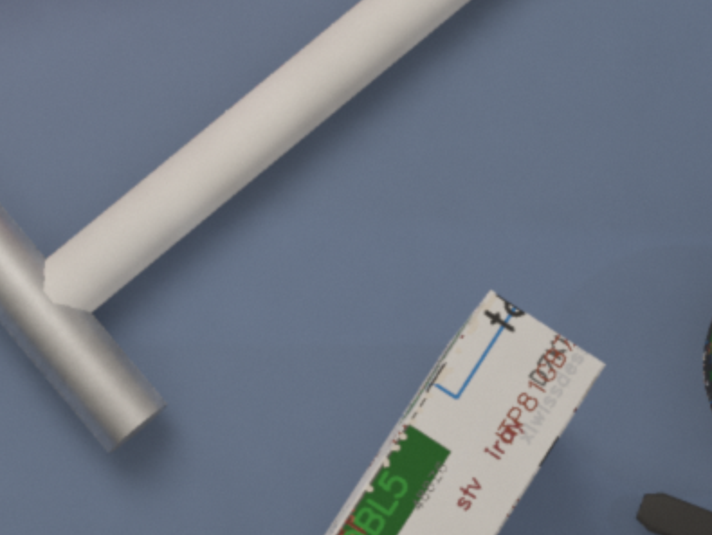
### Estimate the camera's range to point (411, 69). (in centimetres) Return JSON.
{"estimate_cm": 114}

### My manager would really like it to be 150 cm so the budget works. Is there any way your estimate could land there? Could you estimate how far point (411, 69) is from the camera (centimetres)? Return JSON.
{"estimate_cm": 114}

